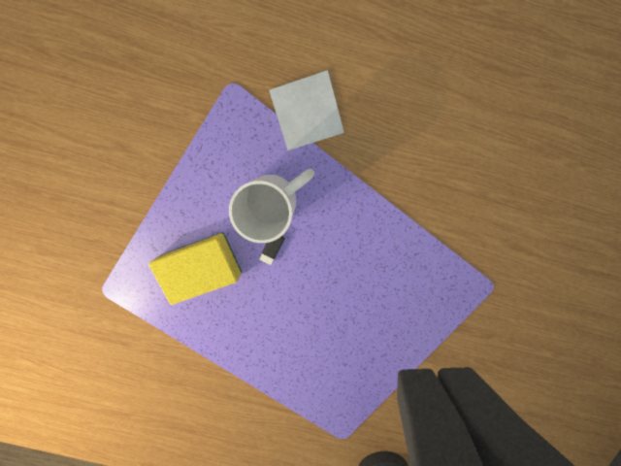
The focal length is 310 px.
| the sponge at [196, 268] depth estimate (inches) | 15.8 |
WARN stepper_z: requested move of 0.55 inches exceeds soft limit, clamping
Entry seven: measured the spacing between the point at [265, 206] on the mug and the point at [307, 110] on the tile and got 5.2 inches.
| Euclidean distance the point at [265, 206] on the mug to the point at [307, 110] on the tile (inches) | 5.2 |
